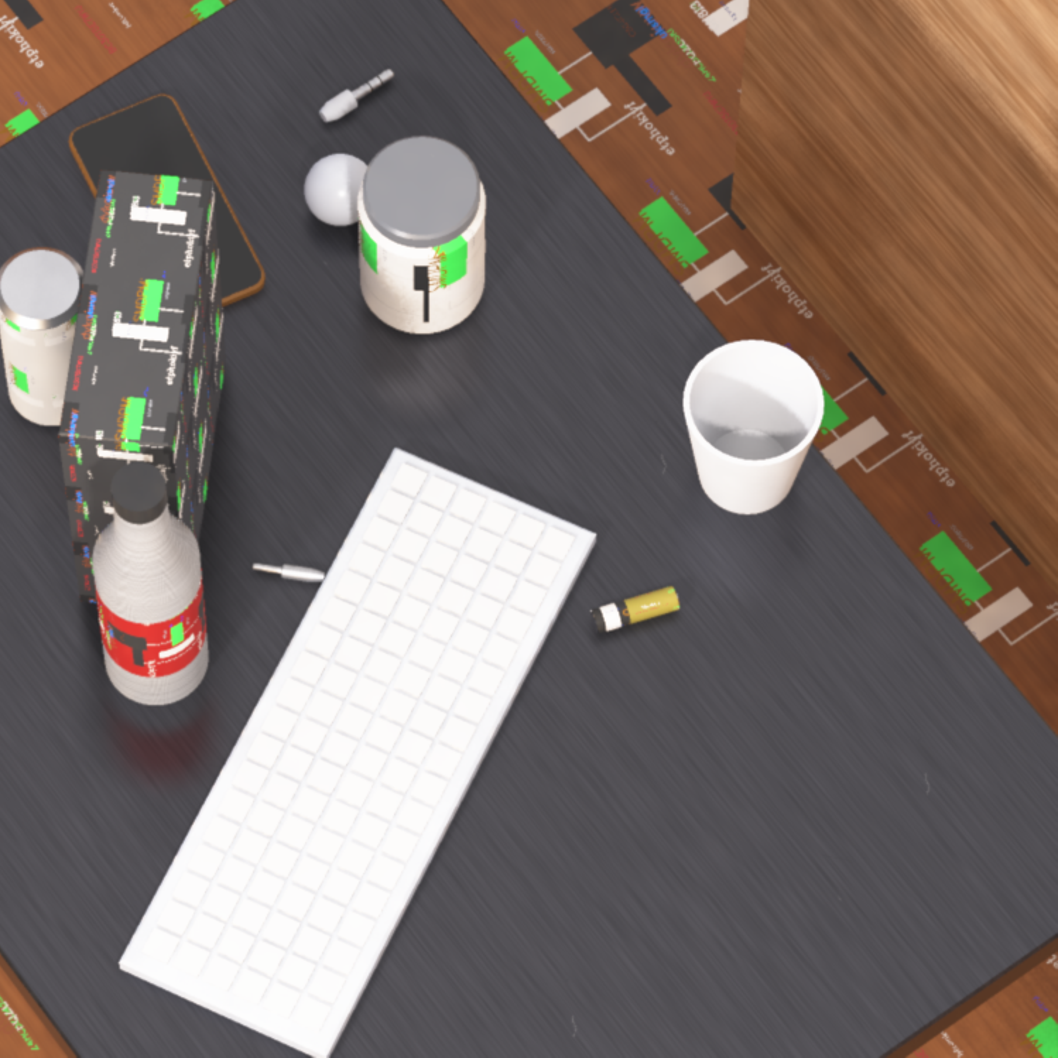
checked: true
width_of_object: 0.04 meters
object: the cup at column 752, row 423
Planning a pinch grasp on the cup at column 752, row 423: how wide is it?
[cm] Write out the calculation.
Physical size = 4.0 cm (from the question)
So the width is 4.0 cm.
